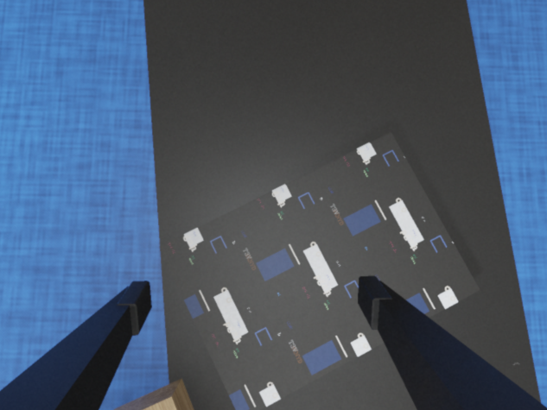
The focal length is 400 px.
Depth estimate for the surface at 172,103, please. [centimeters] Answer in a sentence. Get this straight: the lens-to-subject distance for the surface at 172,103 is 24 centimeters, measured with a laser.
The depth is 24 centimeters.
